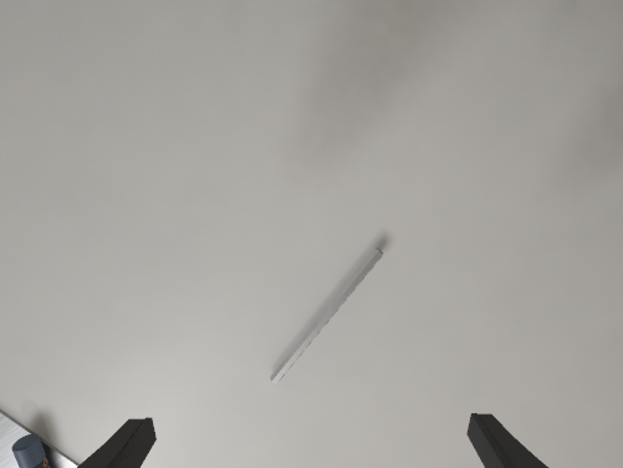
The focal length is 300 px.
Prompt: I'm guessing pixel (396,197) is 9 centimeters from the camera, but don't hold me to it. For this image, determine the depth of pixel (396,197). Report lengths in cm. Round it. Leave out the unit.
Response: 12

